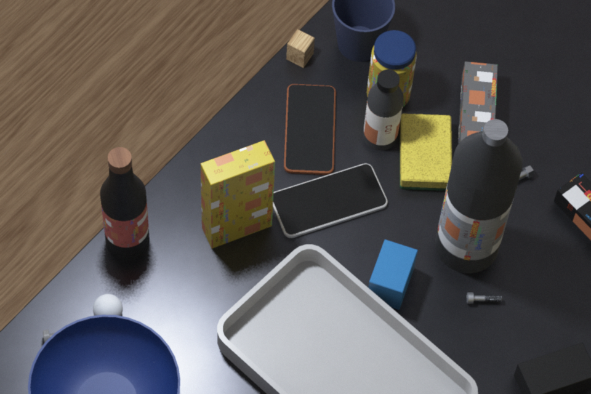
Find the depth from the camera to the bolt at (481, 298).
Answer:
252cm
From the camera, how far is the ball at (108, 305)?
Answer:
246cm
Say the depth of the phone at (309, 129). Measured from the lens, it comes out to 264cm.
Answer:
264cm
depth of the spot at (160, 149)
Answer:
356cm
